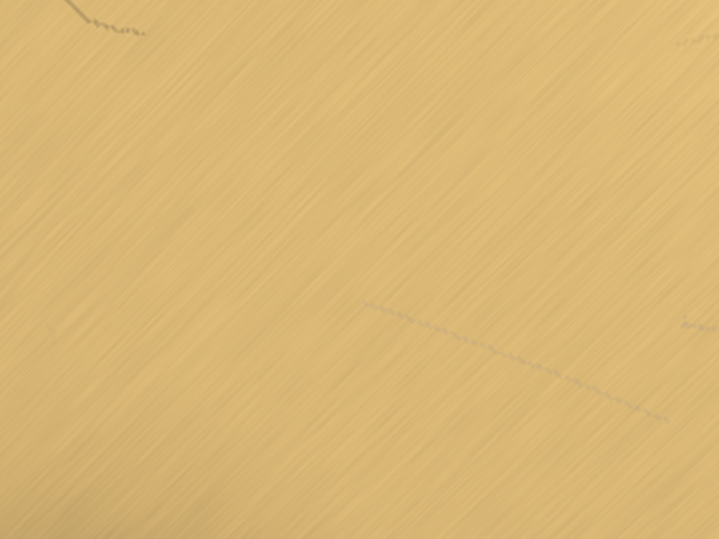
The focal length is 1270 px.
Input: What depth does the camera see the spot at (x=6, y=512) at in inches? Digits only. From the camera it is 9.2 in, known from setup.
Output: 9.2
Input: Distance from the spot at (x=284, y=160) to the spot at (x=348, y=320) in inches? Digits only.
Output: 1.2
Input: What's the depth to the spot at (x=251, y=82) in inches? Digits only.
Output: 8.8
